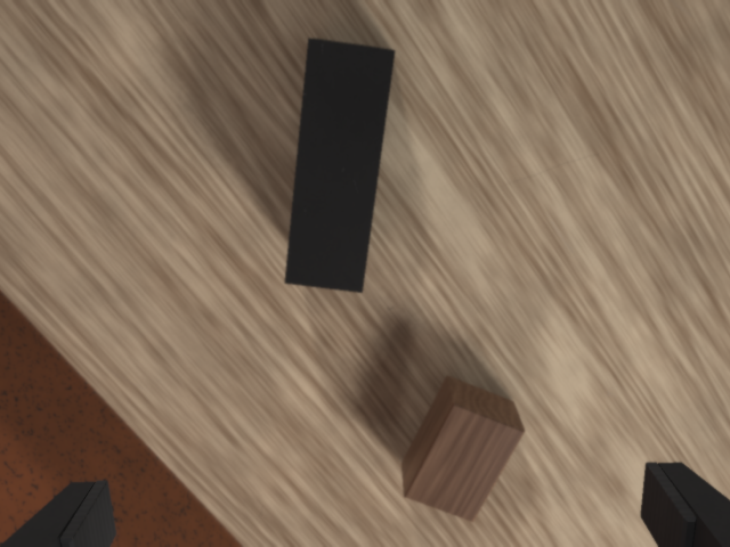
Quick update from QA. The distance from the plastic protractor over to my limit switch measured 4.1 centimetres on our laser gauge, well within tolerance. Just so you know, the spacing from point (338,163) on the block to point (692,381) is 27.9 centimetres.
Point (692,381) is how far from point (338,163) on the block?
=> 27.9 centimetres
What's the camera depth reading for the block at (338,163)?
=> 35 centimetres
